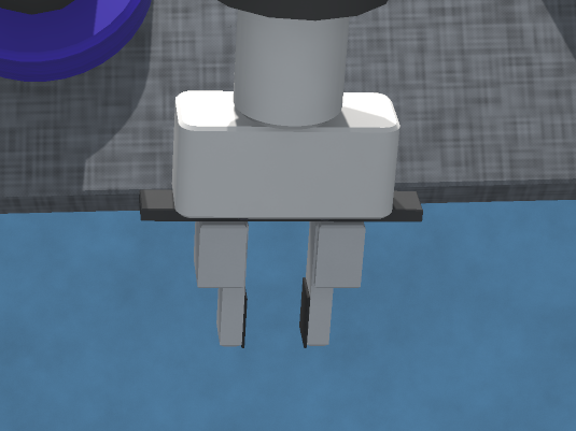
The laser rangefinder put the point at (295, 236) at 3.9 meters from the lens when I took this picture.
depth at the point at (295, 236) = 3.9 meters
